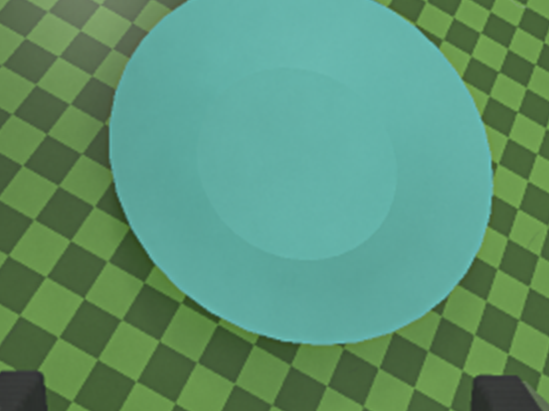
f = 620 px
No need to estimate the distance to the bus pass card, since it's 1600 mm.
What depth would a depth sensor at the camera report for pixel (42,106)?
234 mm

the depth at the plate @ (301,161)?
248 mm

